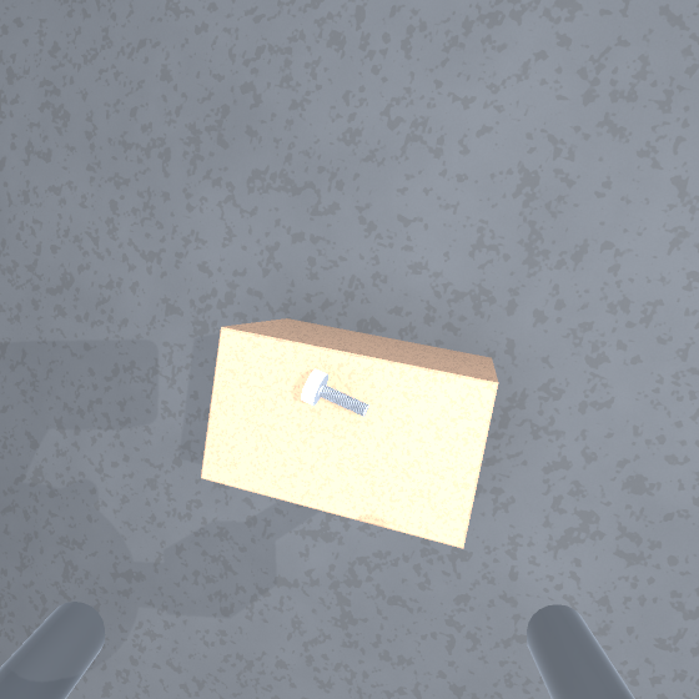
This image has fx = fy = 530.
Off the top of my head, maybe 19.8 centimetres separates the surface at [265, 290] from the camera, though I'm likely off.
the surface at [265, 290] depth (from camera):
27 centimetres
